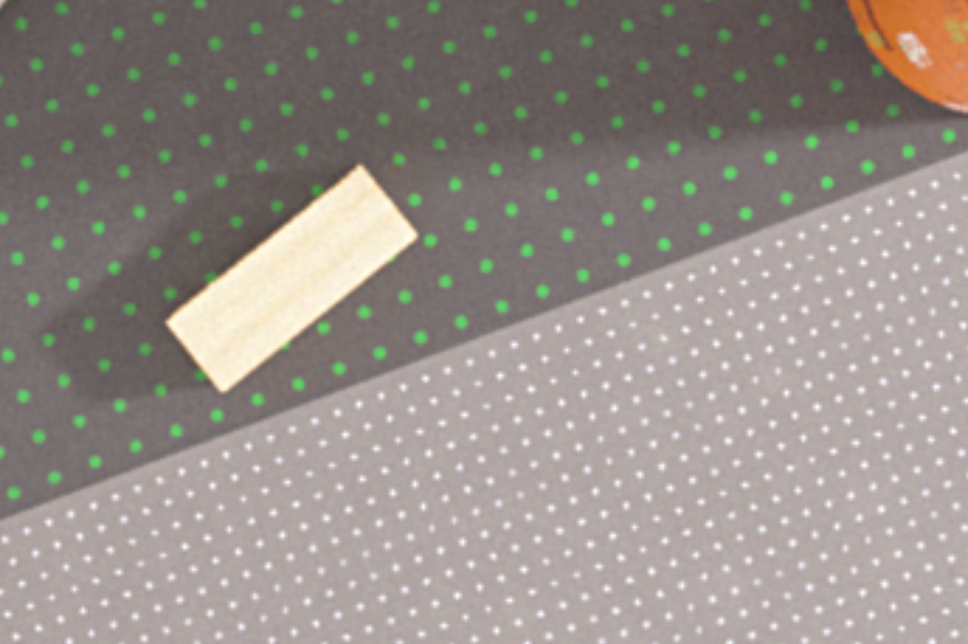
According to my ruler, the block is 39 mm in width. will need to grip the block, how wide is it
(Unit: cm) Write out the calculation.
Actual span ≈ 3.9 cm (your figure)
No estimate is needed, so the answer is 3.9 cm.
